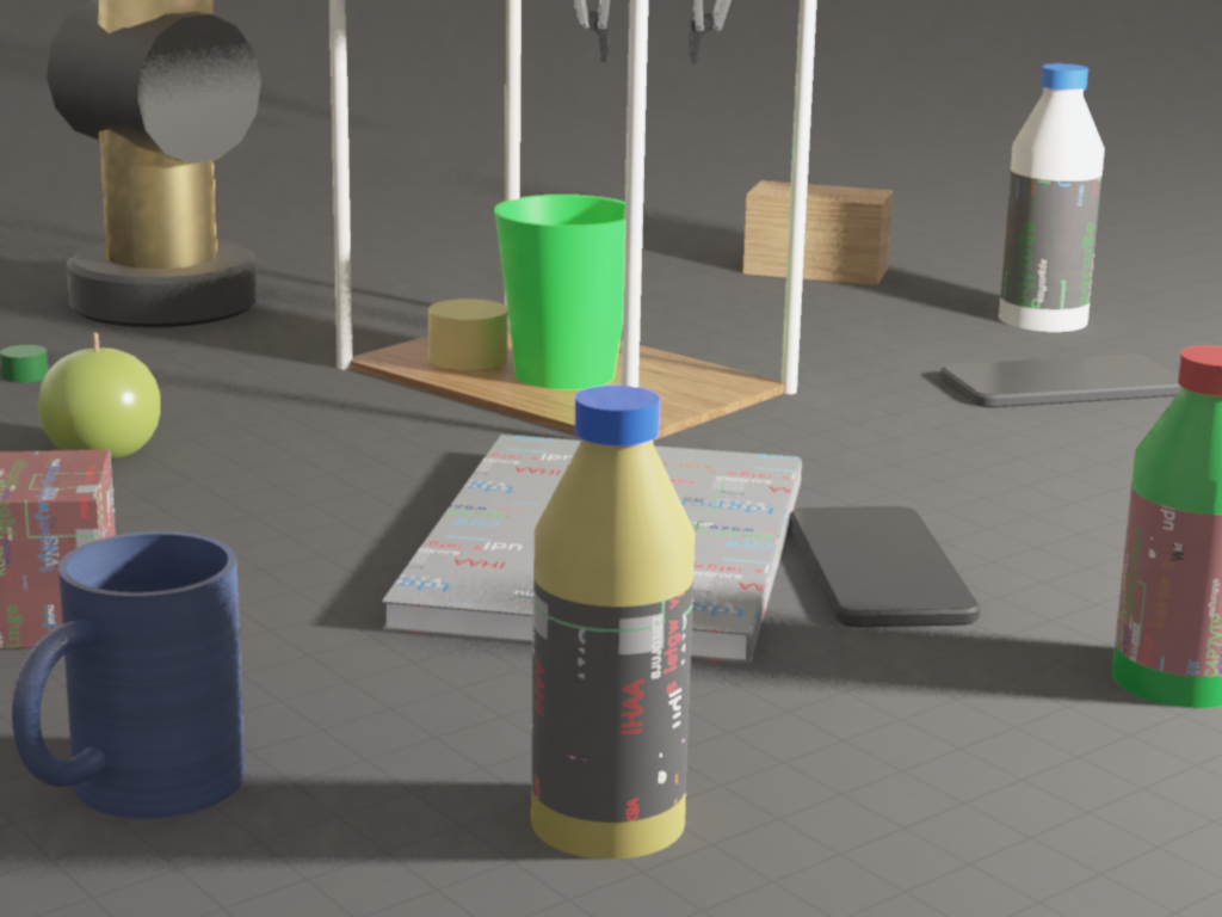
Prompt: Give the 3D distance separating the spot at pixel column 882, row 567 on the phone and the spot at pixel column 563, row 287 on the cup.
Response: 0.331 m.

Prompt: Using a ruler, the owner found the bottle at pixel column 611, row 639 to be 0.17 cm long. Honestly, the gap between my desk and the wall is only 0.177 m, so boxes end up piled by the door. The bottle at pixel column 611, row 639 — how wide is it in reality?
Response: 0.057 m.

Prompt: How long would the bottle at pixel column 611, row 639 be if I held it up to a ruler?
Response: Roughly 0.173 m. The 0.17 cm figure must have the wrong number or unit.

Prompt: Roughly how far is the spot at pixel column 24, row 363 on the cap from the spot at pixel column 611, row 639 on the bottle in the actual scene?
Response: 0.68 m.

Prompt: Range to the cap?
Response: 1.321 m.

